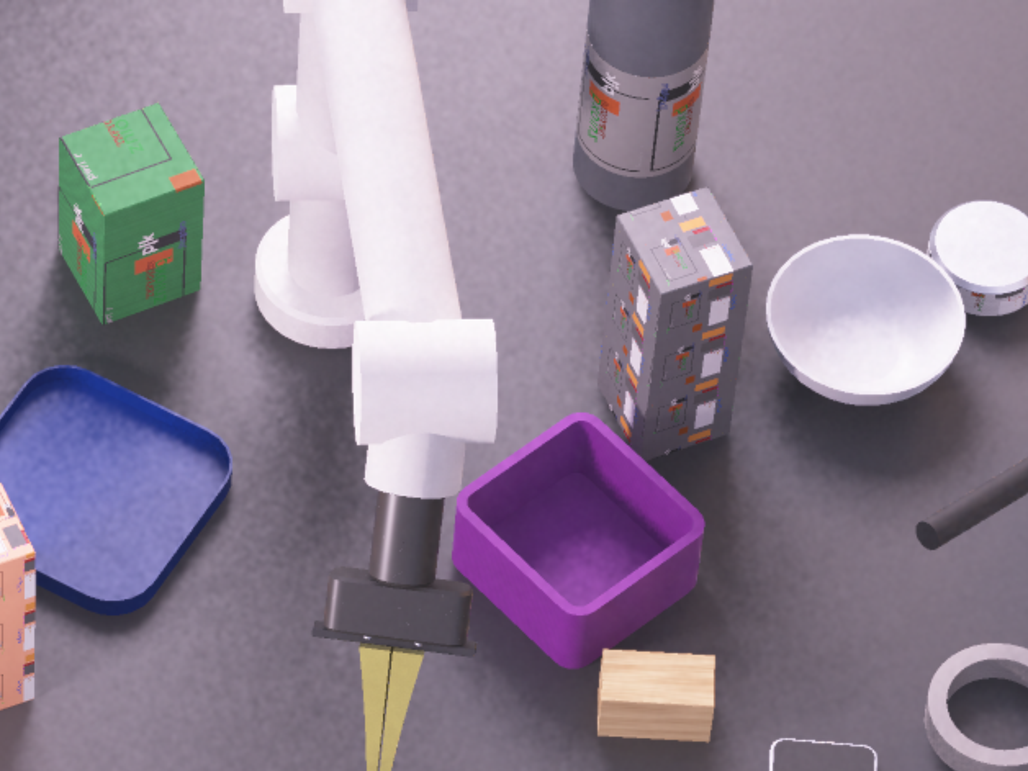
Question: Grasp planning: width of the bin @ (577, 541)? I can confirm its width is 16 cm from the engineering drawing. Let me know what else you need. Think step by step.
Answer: Actual size = 16.0 cm (your figure)
No estimate is needed, so the answer is 16.0 cm.
